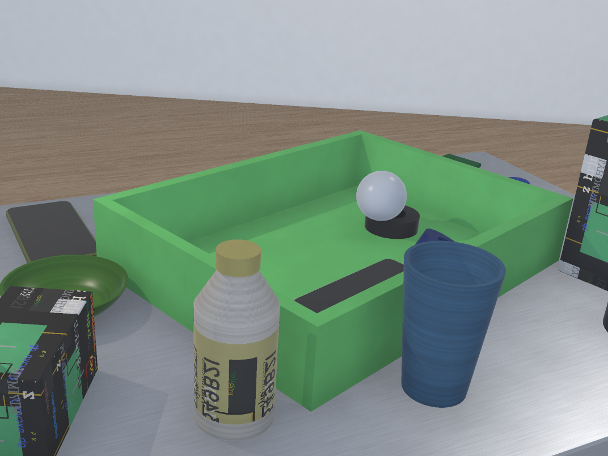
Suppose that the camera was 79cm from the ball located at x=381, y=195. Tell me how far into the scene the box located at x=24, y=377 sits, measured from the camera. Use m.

0.444

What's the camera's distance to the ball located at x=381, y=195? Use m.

0.79

